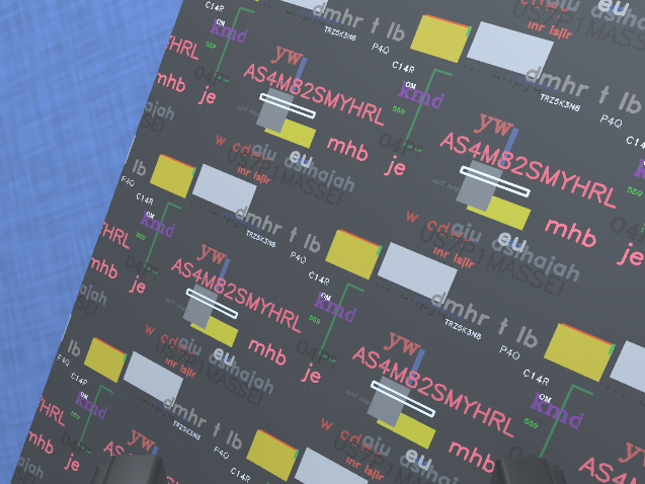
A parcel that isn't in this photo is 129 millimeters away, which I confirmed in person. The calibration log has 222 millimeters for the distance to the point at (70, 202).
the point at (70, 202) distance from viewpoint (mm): 222
